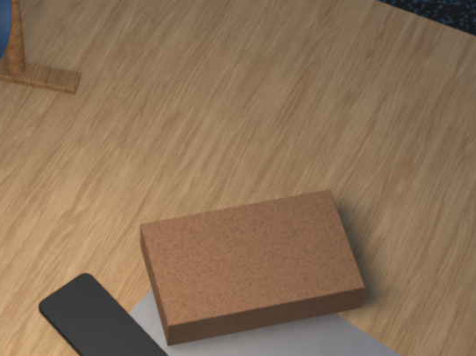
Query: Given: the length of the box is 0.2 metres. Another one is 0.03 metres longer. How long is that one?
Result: 0.23 metres
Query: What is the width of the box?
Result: 0.13 metres
